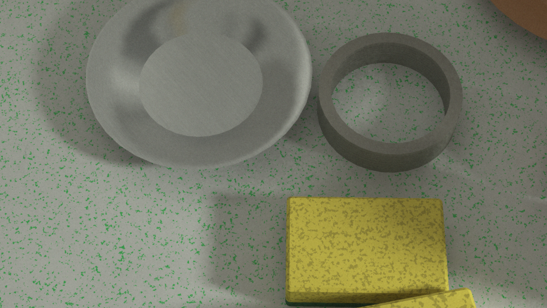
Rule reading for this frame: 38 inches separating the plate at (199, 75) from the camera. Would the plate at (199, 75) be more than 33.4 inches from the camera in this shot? yes
